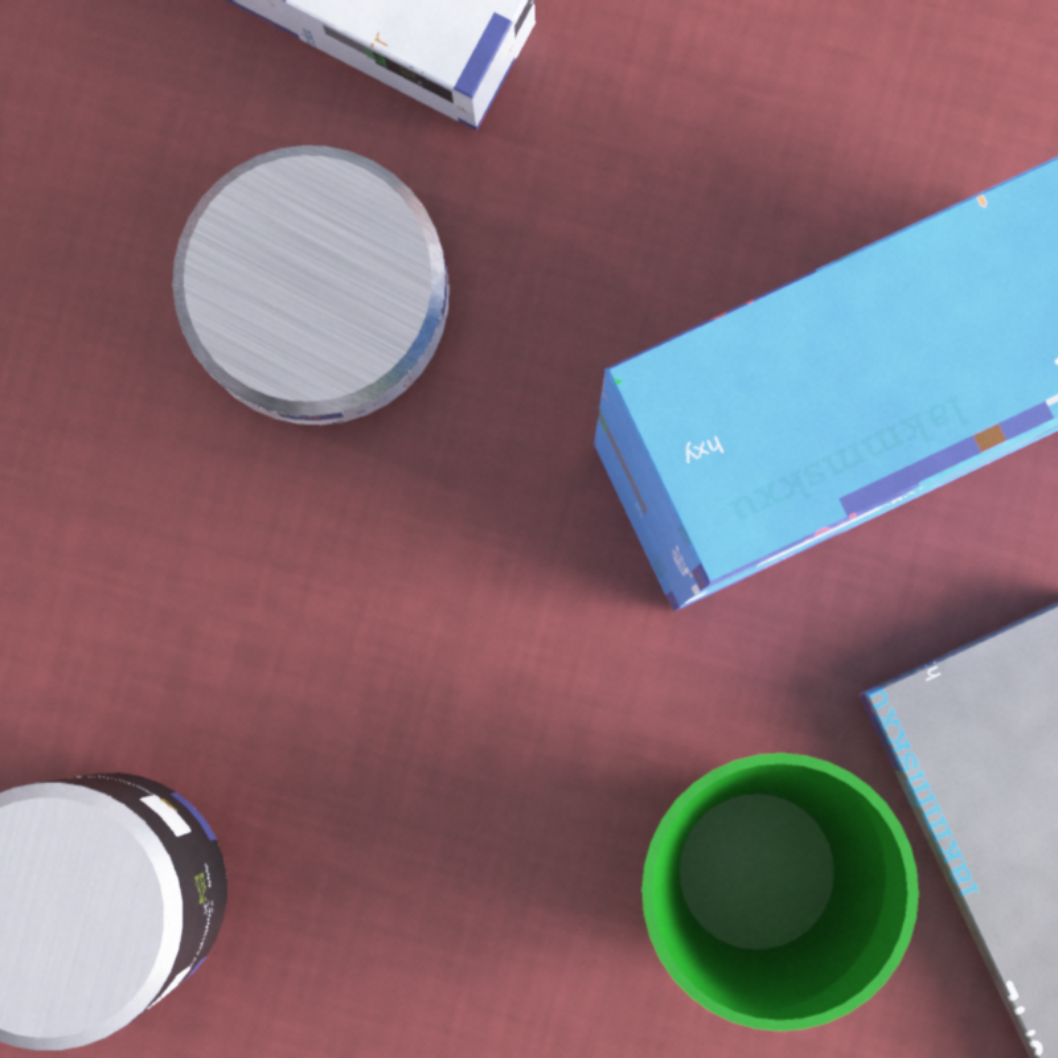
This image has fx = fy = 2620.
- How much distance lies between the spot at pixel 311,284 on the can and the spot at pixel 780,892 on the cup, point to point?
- In the real scene, the spot at pixel 311,284 on the can and the spot at pixel 780,892 on the cup are separated by 24.2 cm, point to point.
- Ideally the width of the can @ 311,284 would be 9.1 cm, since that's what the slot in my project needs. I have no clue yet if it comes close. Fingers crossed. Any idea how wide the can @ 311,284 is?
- The can @ 311,284 measures 8.7 cm across.
